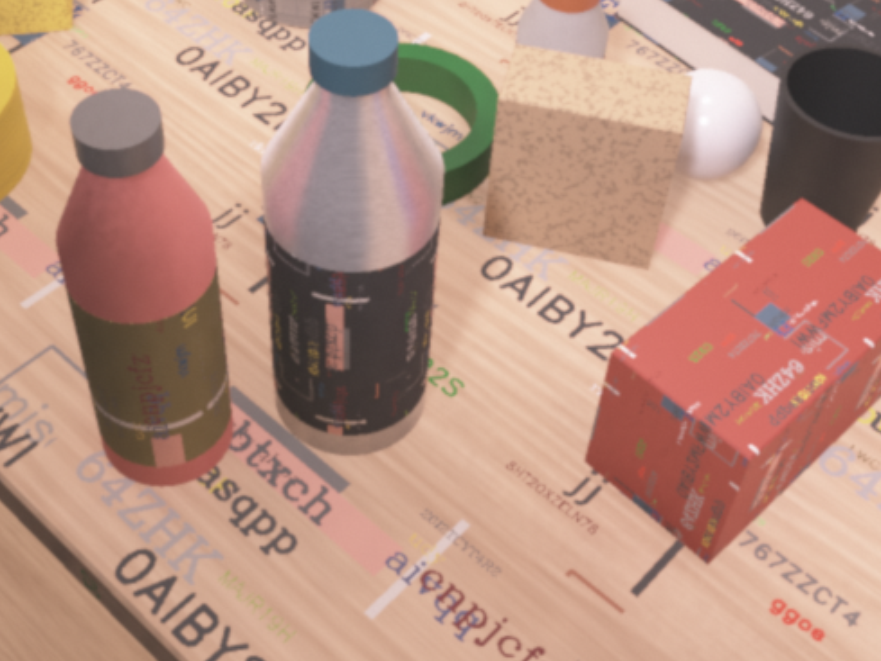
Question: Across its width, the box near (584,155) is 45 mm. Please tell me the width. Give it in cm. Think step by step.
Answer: Real span = 4.5 cm (given)
So the width is 4.5 cm.
